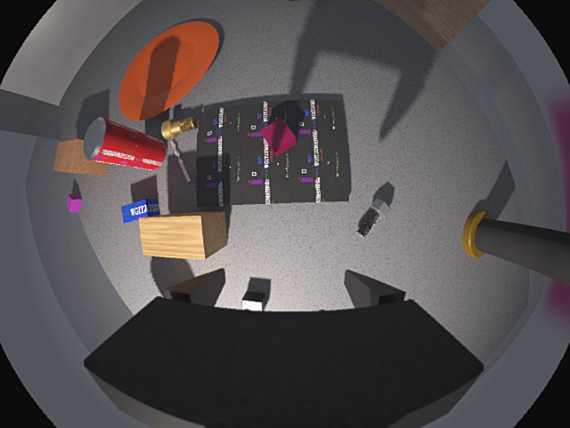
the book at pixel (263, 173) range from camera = 24.5 cm
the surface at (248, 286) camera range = 27.1 cm
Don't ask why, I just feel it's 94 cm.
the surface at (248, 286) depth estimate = 27.1 cm
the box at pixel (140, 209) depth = 24 cm
